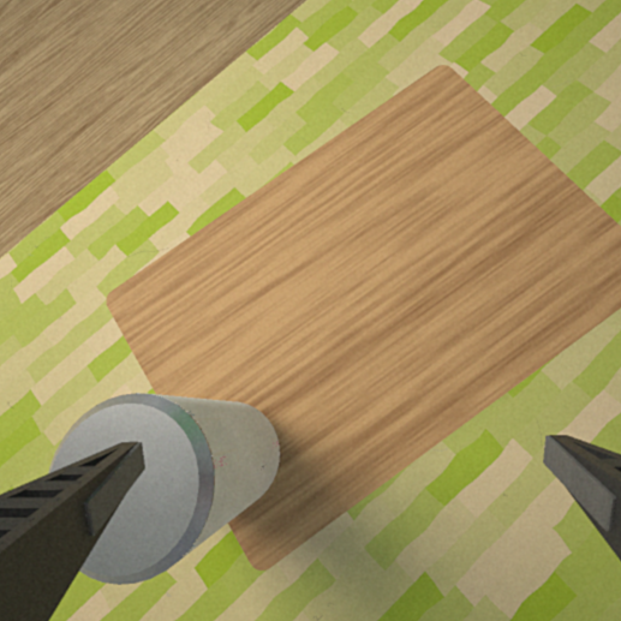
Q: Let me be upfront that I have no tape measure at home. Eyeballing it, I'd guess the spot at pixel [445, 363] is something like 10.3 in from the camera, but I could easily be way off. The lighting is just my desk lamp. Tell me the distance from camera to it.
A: approximately 10.1 in
